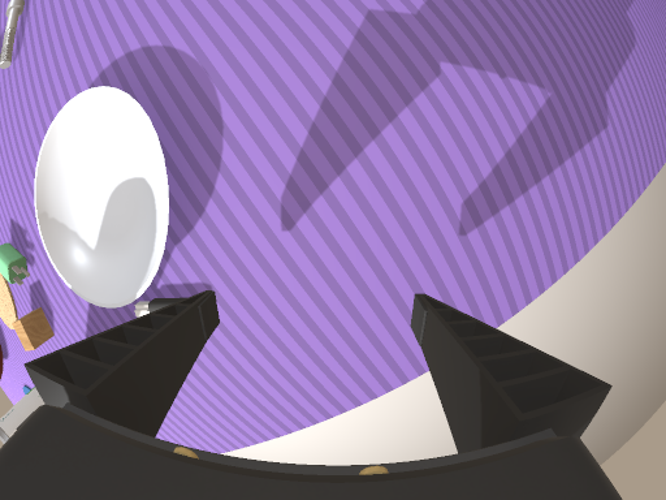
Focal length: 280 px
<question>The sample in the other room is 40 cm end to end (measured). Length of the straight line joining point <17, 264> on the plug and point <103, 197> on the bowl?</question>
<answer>16.6 cm</answer>
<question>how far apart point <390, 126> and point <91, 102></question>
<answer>18.8 cm</answer>
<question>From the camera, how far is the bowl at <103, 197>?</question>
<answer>14.8 cm</answer>
